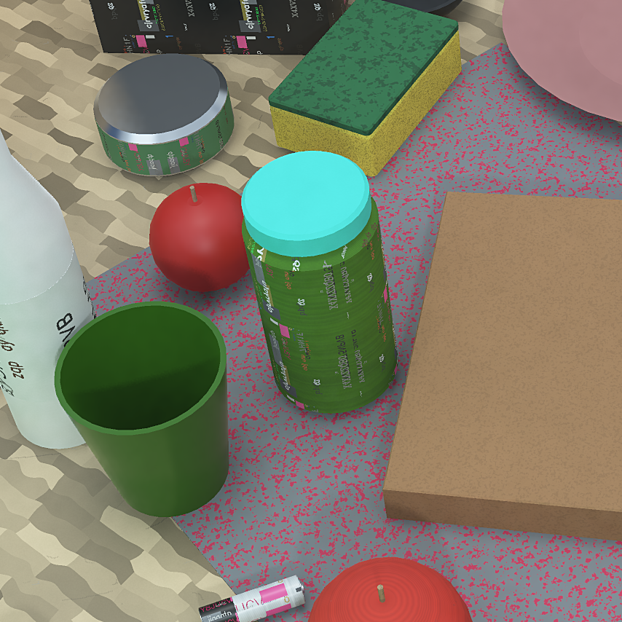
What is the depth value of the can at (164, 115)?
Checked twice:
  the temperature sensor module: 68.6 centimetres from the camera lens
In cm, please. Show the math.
Actual size: about 8.3 cm
Opposite edges: (98, 131), (229, 98)
Size in the image = sqrt((229 - 98)^2 + (131 - 98)^2) = 135 px
Focal length: about 1640 px
Depth = focal length * actual size / size in the image = 1640 * 8.3 / 135 = 100.8 cm
